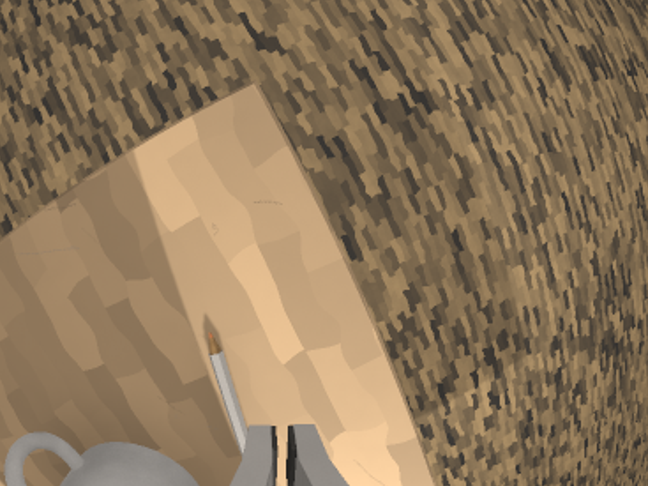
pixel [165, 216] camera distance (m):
0.174
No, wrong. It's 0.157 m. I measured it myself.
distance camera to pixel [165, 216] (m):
0.157
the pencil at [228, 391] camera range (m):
0.164
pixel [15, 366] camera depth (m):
0.154
